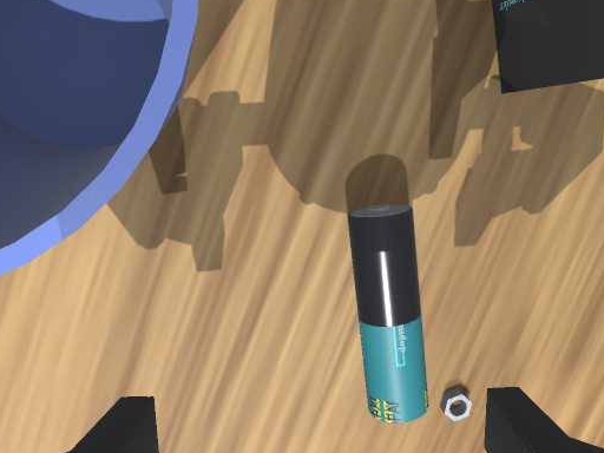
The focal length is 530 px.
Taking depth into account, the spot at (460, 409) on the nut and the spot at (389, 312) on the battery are 6 cm apart.
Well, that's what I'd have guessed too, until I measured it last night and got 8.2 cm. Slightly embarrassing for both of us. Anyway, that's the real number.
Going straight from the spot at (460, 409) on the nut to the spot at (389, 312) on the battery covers 8.2 cm.
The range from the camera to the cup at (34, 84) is 21.6 cm.
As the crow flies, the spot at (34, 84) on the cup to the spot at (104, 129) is 3 cm.
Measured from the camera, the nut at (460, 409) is 26.2 cm away.
